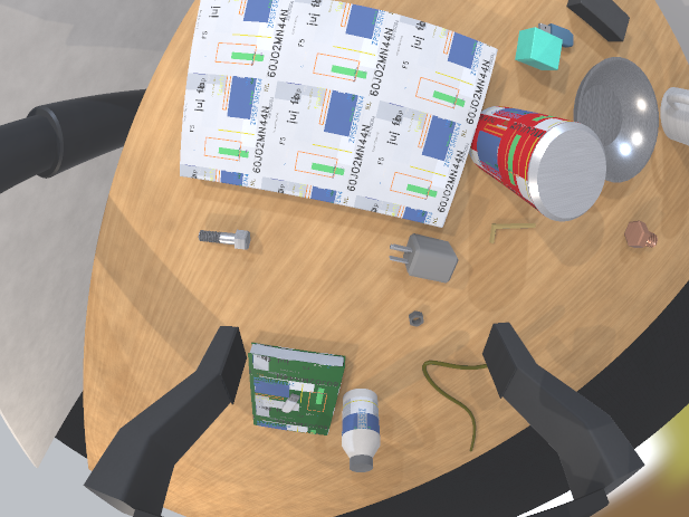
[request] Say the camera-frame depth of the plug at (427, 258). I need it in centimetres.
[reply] approximately 28.6 centimetres
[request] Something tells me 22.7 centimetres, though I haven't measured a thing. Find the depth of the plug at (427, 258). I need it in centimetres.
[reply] approximately 28.6 centimetres
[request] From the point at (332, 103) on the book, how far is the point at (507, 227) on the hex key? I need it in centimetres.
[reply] approximately 21.1 centimetres
